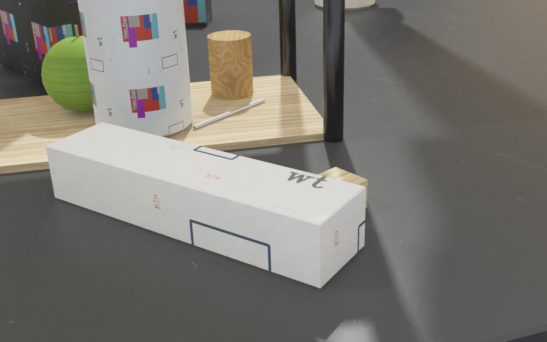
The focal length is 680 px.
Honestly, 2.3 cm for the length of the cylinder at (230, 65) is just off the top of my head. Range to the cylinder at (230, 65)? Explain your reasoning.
Physical span ~ 6.0 cm
Edges: (228, 30), (233, 100)
Span in pixels = sqrt((233 - 228)**2 + (100 - 30)**2) = 70 px
Depth = focal length * physical span / span in pixels = 680 * 6.0 / 70 = 58.3 cm
